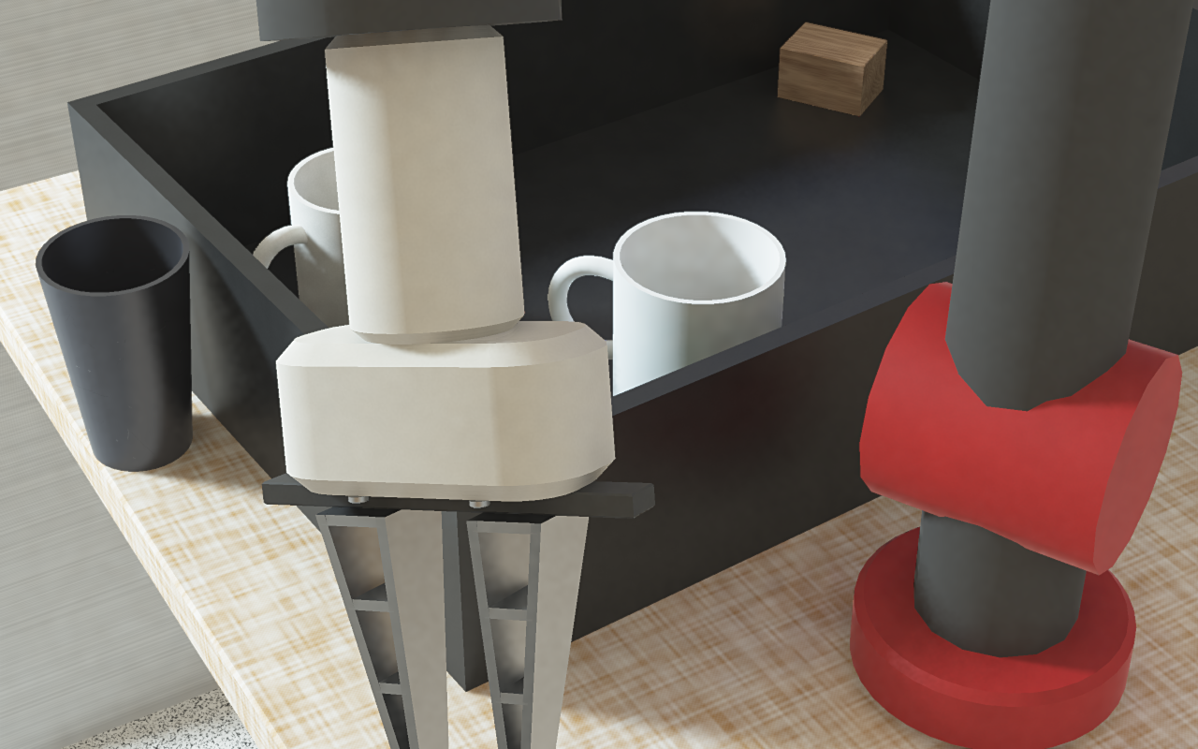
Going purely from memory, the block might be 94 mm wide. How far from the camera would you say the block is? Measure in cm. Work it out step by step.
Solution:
True span ≈ 6.9 cm
Edges: (780, 57), (882, 80)
Span in pixels = sqrt((882 - 780)^2 + (80 - 57)^2) = 105 px
Focal length ≈ 2090 px
Depth = focal length * true span / span in pixels = 2090 * 6.9 / 105 = 137.3 cm
